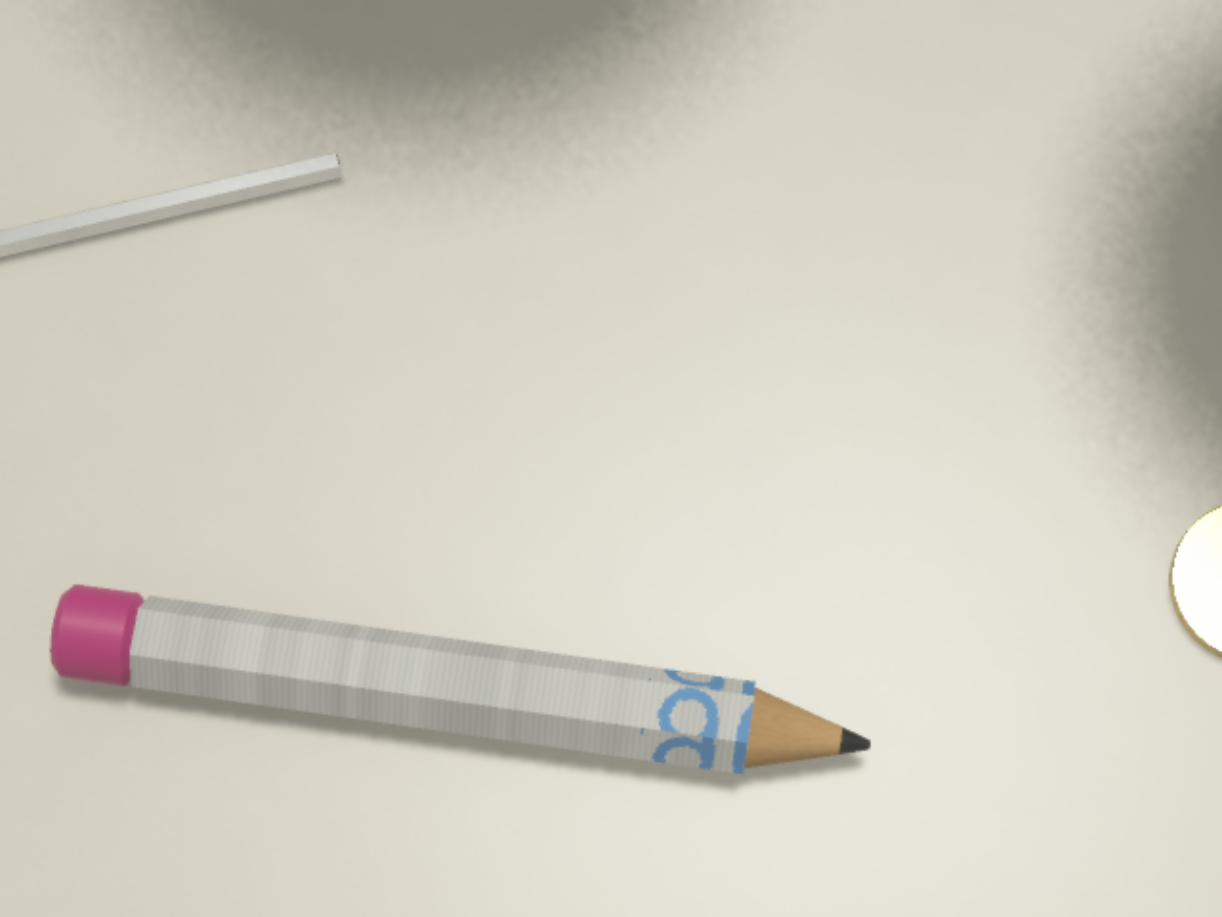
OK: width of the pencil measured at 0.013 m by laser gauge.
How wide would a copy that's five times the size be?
0.065 m
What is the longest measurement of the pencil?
0.115 m
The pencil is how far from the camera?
0.415 m
